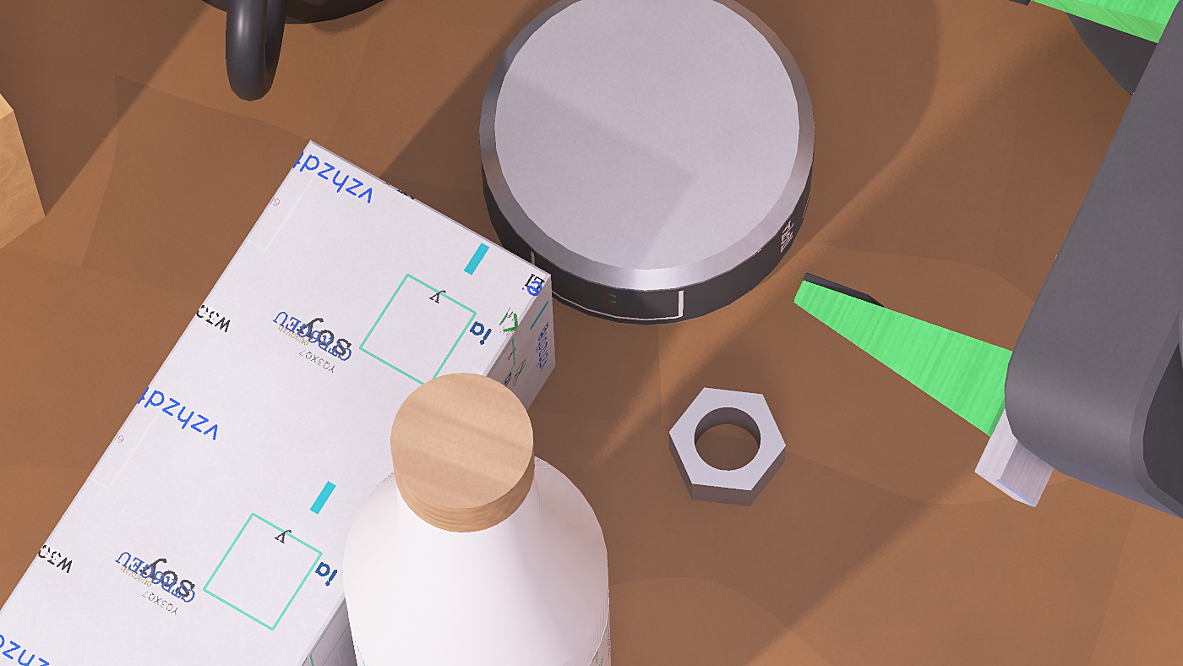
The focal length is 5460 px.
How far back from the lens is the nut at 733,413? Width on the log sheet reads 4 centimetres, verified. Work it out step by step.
Physical size ≈ 4.0 cm, as given
Edges: (669, 440), (784, 453)
Size in pixels = sqrt((784 - 669)^2 + (453 - 440)^2) = 116 px
Depth = focal length * physical size / size in pixels = 5460 * 4.0 / 116 = 188.3 cm
